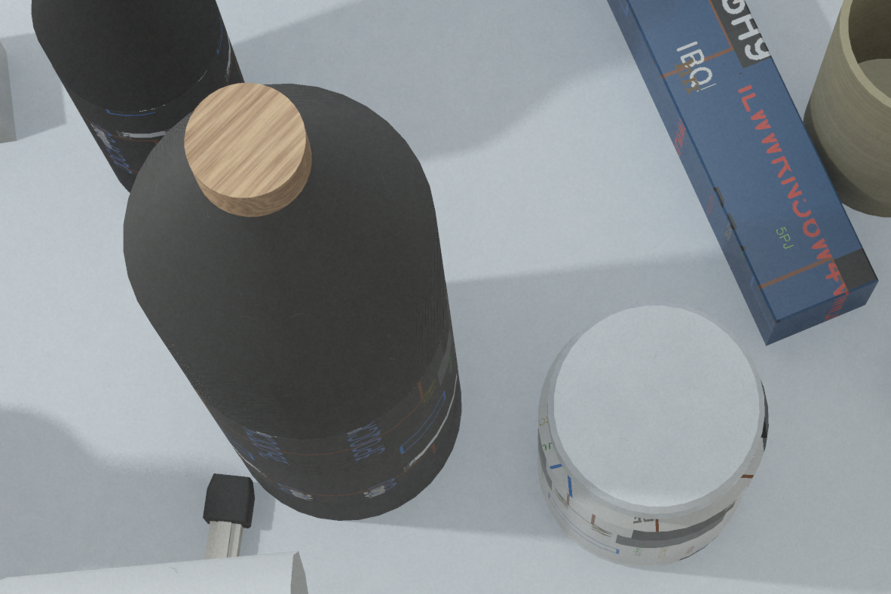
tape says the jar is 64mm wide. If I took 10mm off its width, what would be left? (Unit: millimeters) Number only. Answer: 54
